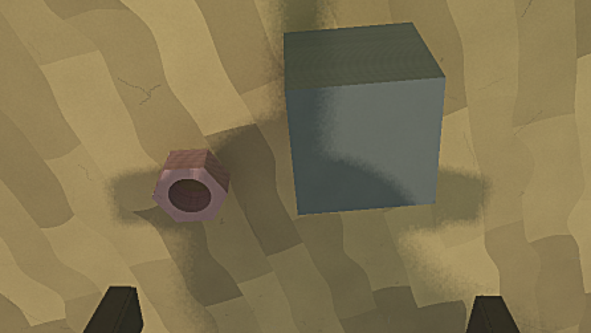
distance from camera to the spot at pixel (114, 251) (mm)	240
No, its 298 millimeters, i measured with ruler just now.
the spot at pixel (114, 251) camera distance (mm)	298
